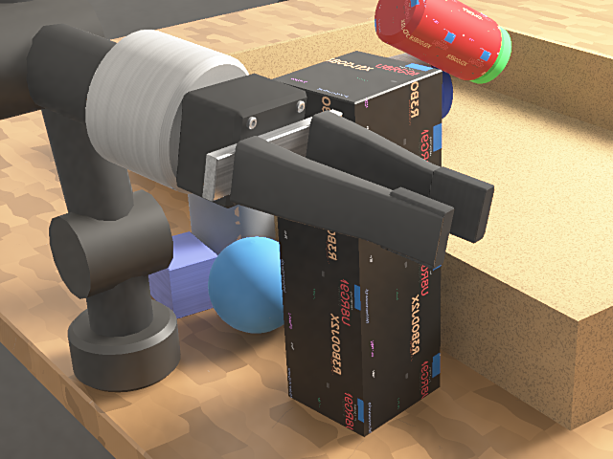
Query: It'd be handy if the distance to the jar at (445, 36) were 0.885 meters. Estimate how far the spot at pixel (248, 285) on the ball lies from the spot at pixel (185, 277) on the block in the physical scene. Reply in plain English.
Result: The direct distance between the spot at pixel (185, 277) on the block and the spot at pixel (248, 285) on the ball works out to 0.071 meters.
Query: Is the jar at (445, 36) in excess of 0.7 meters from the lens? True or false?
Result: true
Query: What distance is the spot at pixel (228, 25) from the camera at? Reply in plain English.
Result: Seen from the camera, the spot at pixel (228, 25) lies at a depth of 1.529 meters.
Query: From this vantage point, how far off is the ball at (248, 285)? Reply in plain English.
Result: The depth of the ball at (248, 285) is 0.73 meters.
